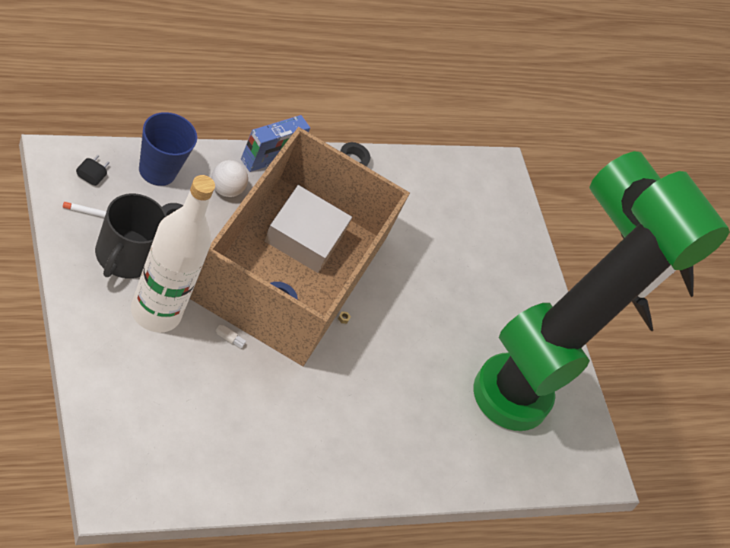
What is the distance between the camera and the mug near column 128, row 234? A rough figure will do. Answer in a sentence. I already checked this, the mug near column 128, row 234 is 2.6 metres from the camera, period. The stated value is 2.6 metres.
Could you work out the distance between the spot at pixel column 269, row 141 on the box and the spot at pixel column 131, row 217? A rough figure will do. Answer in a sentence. I get 0.3 metres.
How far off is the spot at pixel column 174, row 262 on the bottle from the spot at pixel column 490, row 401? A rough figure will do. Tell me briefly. 0.5 metres
